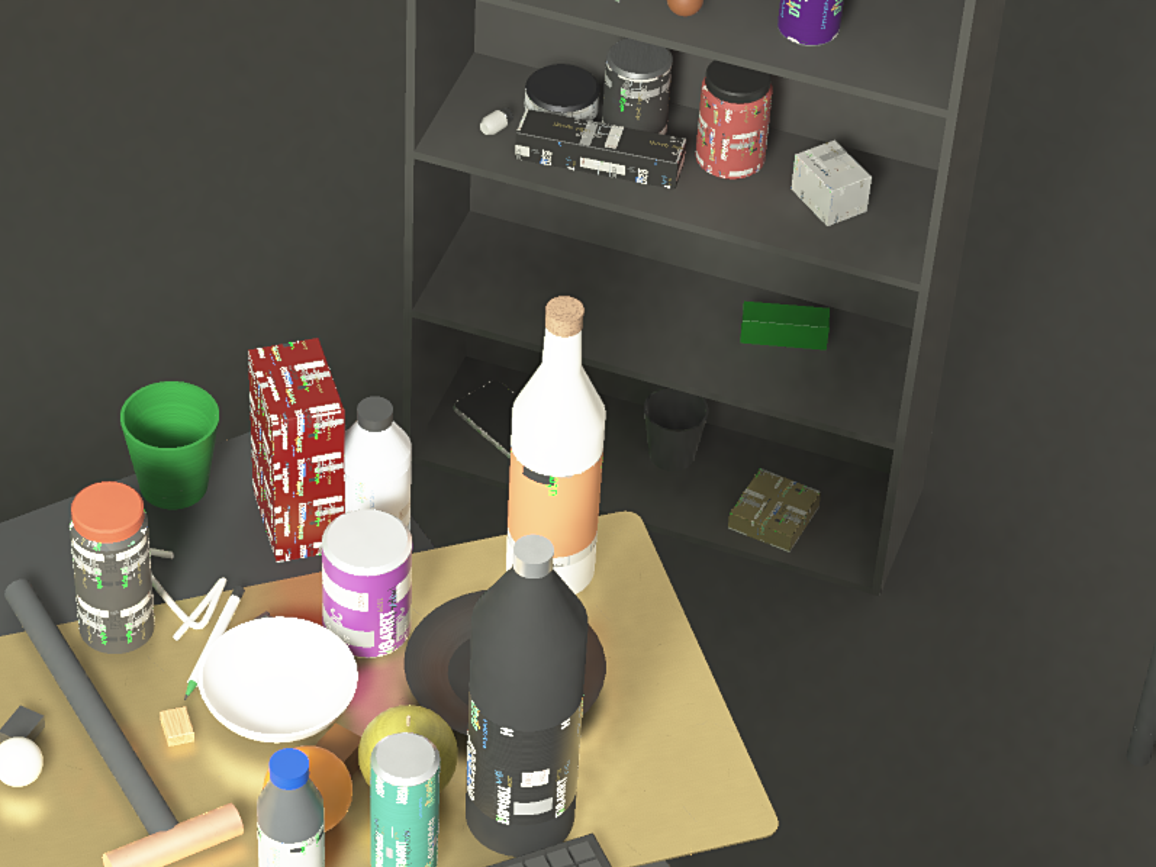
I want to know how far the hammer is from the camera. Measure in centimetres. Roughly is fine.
about 274 centimeters
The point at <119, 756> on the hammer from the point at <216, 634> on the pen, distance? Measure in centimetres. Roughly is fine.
about 16 centimeters
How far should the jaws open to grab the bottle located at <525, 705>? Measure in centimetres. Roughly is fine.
about 9 centimeters
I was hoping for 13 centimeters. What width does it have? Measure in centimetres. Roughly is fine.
about 9 centimeters
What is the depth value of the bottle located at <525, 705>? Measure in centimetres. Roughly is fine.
about 257 centimeters
